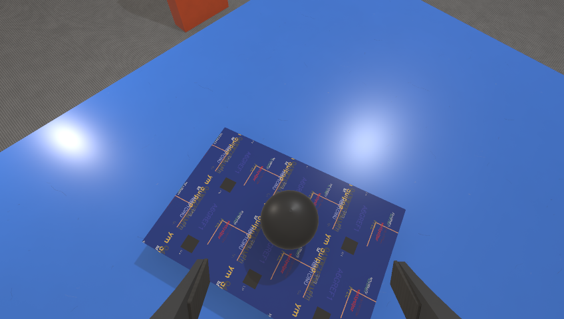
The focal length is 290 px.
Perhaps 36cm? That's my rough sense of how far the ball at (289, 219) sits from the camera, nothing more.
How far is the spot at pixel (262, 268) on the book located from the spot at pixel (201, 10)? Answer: They're about 159cm apart.
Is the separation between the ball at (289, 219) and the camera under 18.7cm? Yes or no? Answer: No.
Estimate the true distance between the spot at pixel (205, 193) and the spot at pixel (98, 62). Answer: It's about 149.6cm.
